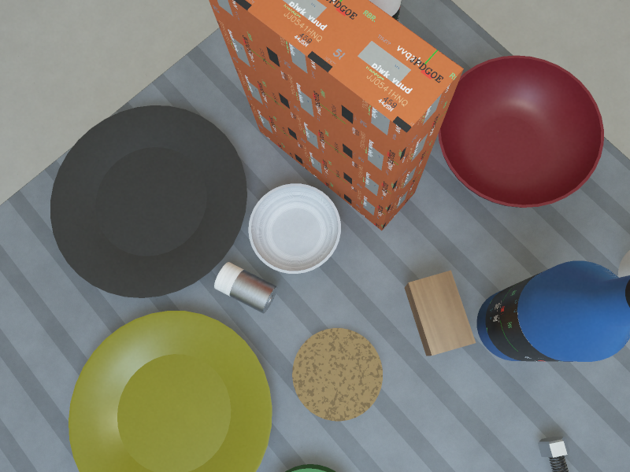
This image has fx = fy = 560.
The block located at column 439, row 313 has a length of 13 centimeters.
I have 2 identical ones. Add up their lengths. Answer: It works out to 26 centimeters.
